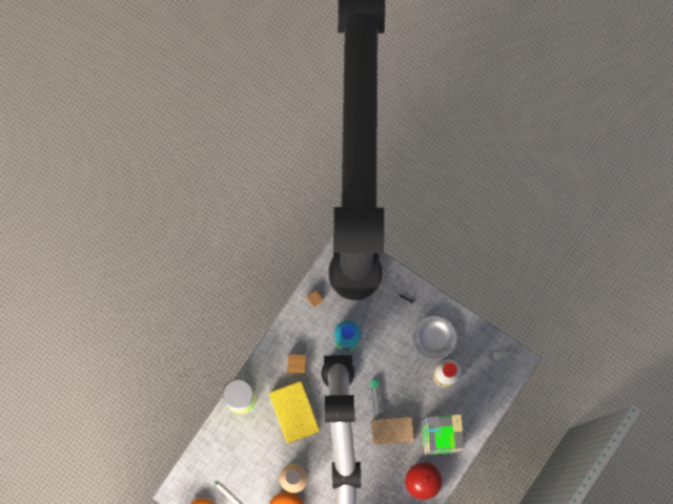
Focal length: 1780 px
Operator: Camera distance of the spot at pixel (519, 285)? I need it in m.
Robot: 4.73 metres from the camera.
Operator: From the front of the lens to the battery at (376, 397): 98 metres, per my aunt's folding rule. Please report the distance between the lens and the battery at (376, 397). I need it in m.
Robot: I think there's been a mix-up: it looks like 3.76 metres, not 98 metres.
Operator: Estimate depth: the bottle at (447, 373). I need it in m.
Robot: Somewhere near 3.64 metres.
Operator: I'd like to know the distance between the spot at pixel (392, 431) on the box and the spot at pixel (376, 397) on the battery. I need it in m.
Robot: Around 0.08 metres, point to point.
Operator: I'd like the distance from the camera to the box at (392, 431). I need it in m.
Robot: It's 3.73 metres away.
